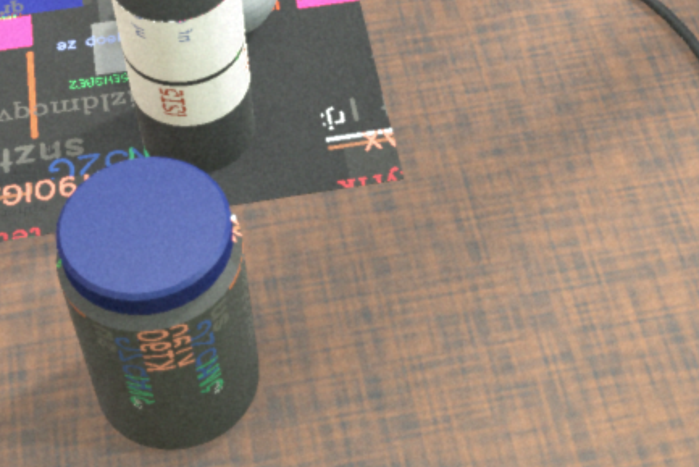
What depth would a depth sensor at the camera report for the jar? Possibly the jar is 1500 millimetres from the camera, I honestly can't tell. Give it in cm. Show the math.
Real size ≈ 7.2 cm
Endpoints: (76, 330), (245, 275)
Size in the image = √((245 - 76)² + (330 - 275)²) = 178 px
Focal length ≈ 1470 px
Distance from the camera = focal length × real size / size in the image = 1470 × 7.2 / 178 = 59.5 cm
